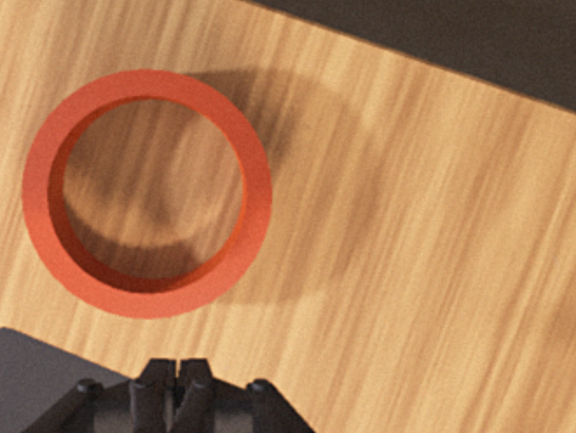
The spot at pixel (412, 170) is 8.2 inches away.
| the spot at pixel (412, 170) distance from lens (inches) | 8.2 |
